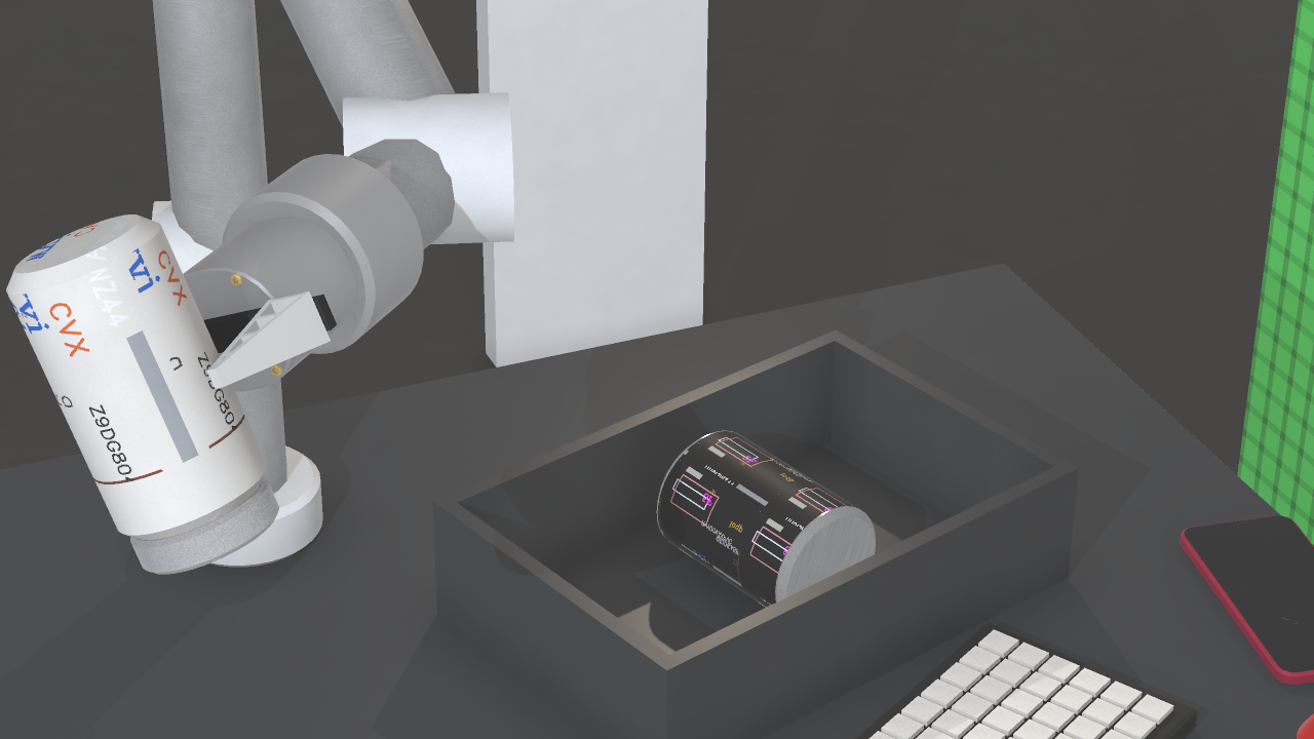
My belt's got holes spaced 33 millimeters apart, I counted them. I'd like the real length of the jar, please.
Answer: 137 millimeters
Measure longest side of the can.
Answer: 114 millimeters
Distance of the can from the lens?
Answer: 1584 millimeters
